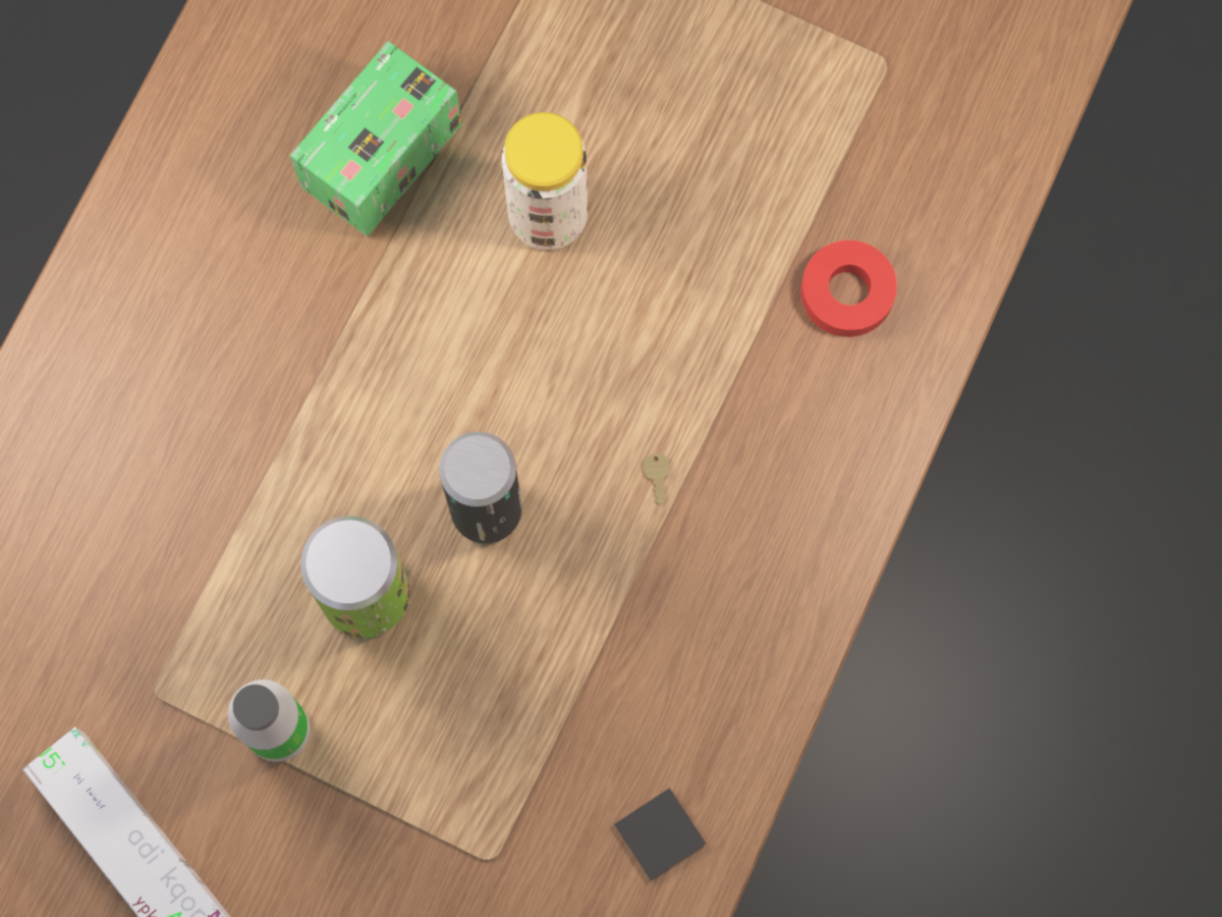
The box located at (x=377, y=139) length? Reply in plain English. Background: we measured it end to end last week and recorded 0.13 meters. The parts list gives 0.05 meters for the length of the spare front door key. The true length of the box located at (x=377, y=139), not its pixel size, is 0.13 meters.
